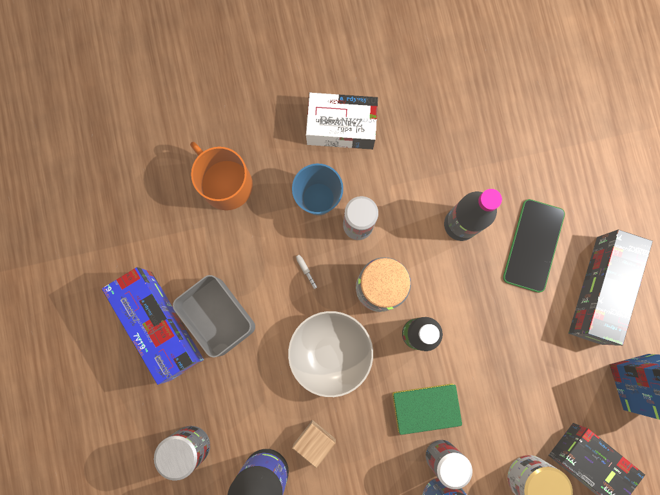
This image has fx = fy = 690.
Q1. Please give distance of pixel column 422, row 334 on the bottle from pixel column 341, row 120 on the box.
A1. 38.6 cm

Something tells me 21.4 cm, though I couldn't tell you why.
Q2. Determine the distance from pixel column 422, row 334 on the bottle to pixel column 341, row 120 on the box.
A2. 38.6 cm

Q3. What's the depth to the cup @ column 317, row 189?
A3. 121.9 cm

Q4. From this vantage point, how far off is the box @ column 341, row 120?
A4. 117.1 cm

